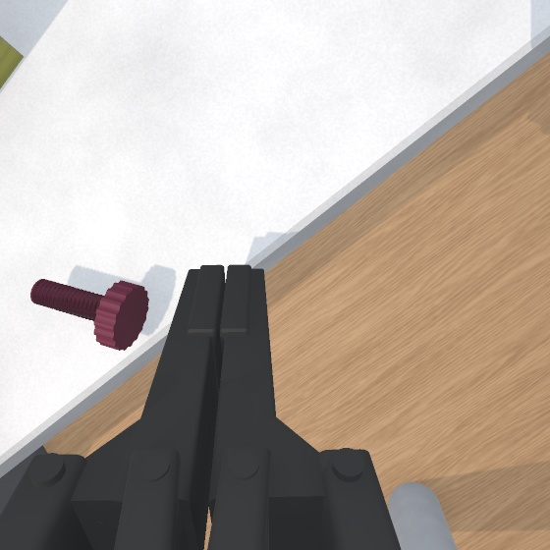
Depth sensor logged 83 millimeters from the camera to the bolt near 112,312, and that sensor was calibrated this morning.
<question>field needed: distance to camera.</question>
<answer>83 millimeters.</answer>
